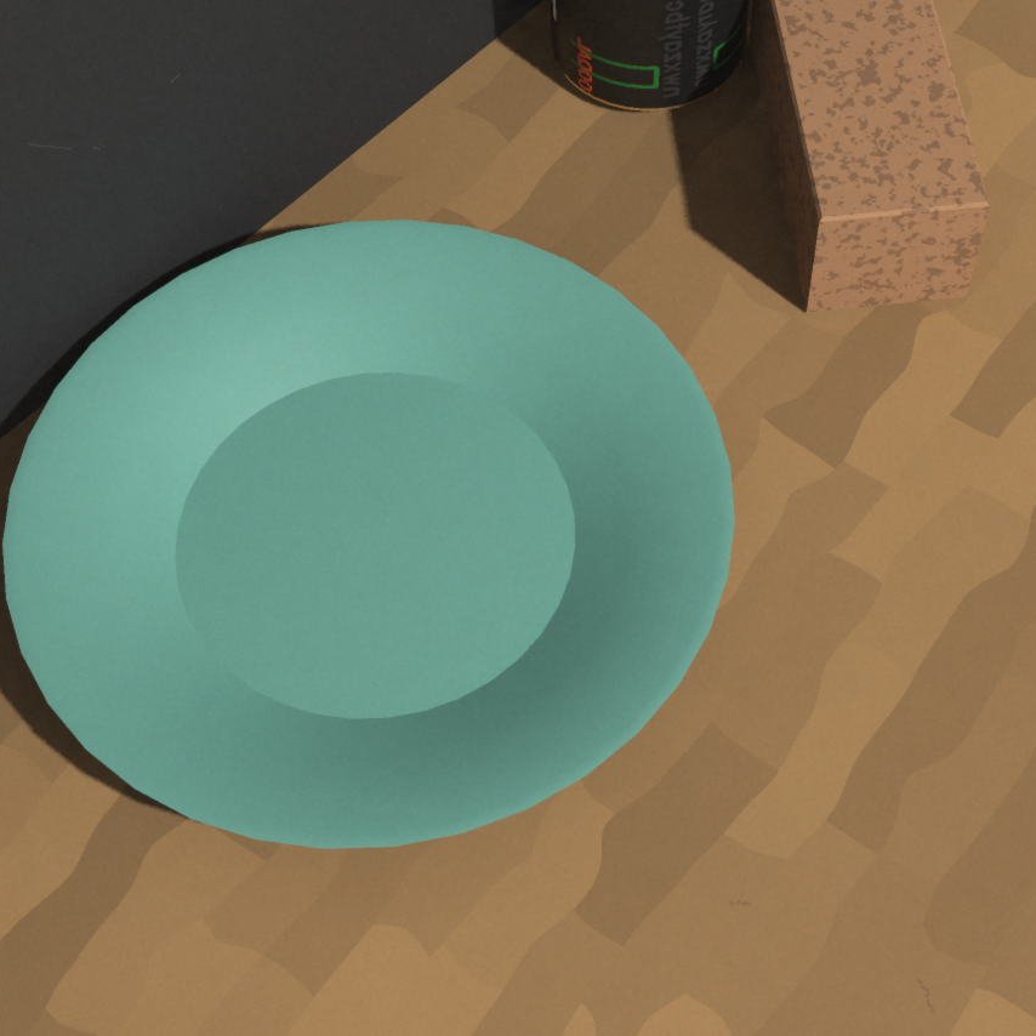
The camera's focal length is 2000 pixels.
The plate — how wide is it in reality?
16cm.
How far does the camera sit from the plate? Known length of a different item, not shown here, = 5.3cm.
47cm.
